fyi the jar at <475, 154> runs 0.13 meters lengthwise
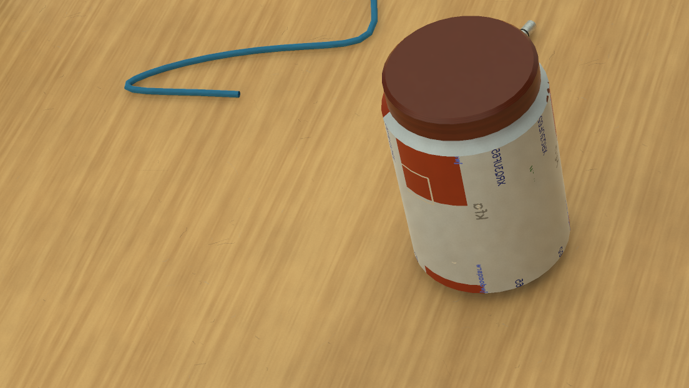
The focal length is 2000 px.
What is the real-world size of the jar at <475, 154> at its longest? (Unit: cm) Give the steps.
Physical size ≈ 13.0 cm (your figure)
So the length is 13.0 cm.
